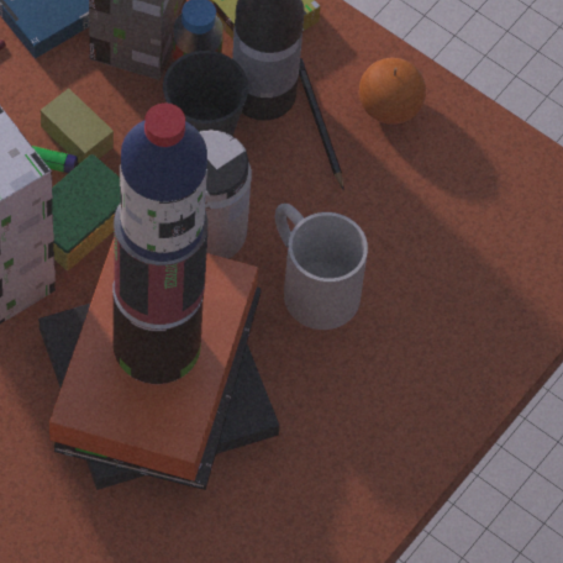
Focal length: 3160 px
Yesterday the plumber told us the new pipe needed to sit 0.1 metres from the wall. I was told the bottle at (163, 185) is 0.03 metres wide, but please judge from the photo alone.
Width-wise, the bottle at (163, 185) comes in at 0.06 metres.
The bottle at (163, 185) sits 2.36 metres from the camera.
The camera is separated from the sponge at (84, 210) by 2.77 metres.
